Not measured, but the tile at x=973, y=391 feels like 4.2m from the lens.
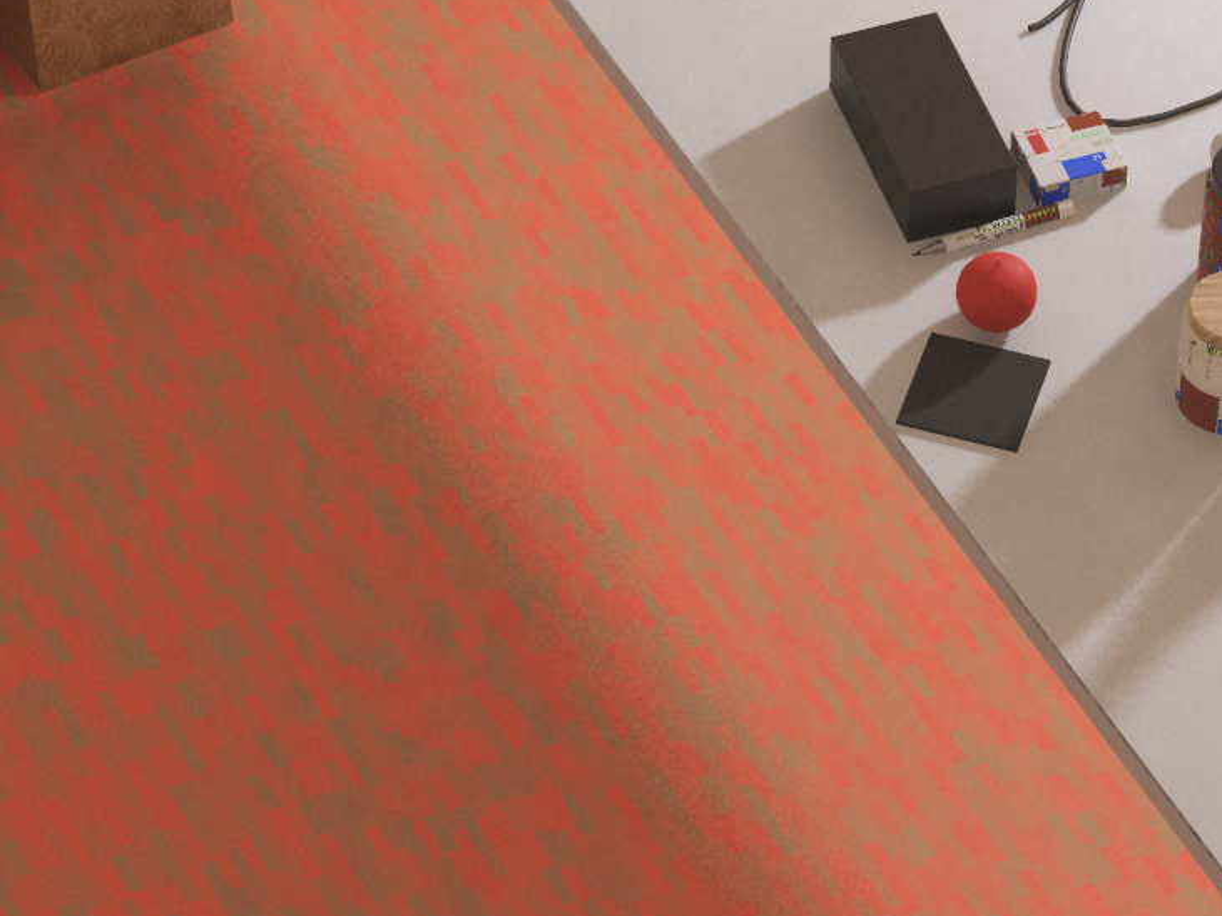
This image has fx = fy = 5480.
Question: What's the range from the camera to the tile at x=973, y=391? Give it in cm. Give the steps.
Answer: Actual span ≈ 10.1 cm
Endpoints: (913, 377), (1033, 406)
Apparent span = √((1033 - 913)² + (406 - 377)²) = 123 px
Distance = focal length × actual span / apparent span = 5480 × 10.1 / 123 = 450.0 cm
